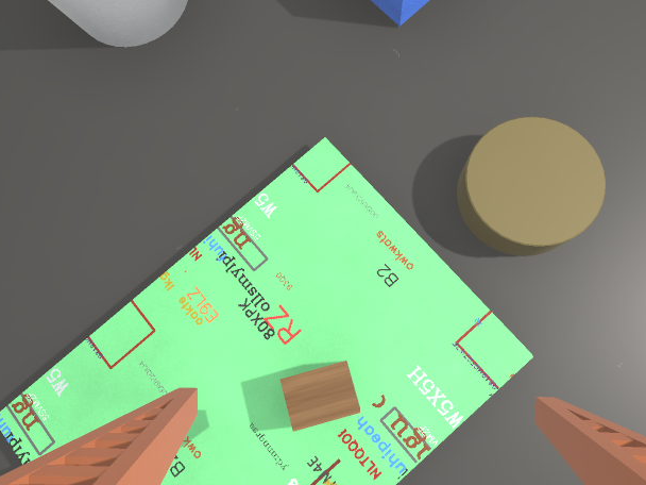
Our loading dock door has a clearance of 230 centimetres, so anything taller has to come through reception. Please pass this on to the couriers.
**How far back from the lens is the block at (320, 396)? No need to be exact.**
21 centimetres.

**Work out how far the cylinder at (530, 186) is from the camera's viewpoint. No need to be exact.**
23 centimetres.

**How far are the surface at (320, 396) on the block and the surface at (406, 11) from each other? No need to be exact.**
18 centimetres.

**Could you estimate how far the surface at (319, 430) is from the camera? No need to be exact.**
23 centimetres.

